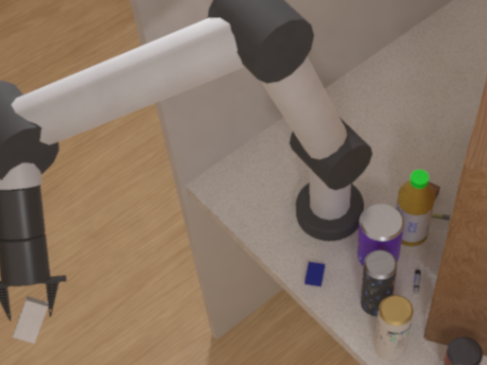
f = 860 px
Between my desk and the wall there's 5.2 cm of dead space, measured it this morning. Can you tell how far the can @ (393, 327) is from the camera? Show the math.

Real size ≈ 5.2 cm
Endpoints: (376, 325), (410, 329)
Size in pixels = √((410 − 376)² + (329 − 325)²) = 34 px
Depth = focal length × real size / size in pixels = 860 × 5.2 / 34 = 131.5 cm
